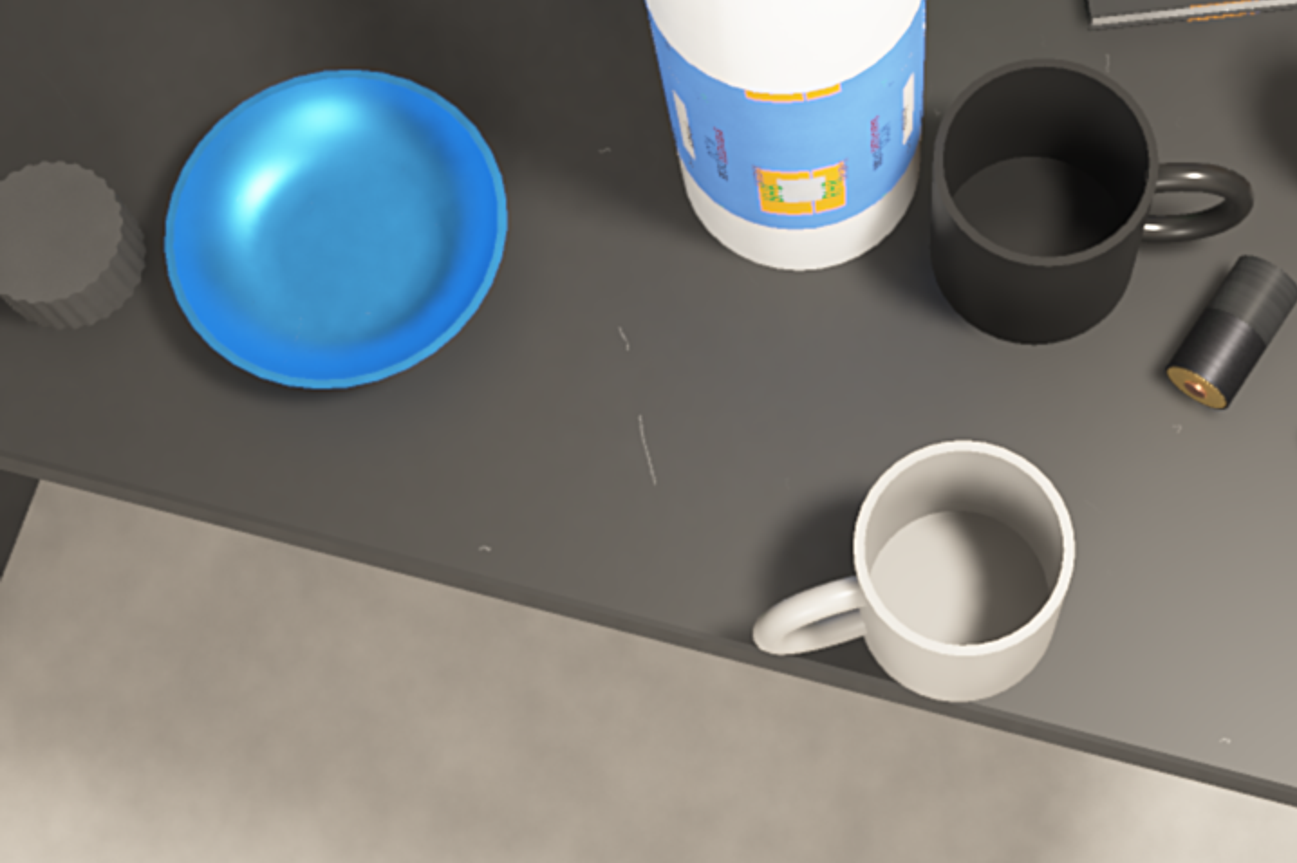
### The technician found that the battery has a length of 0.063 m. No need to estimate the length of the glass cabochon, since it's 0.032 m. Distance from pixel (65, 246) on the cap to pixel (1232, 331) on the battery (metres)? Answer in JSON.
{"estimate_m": 0.467}

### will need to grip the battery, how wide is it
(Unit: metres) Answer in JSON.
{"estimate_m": 0.028}

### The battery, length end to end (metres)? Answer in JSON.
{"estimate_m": 0.063}

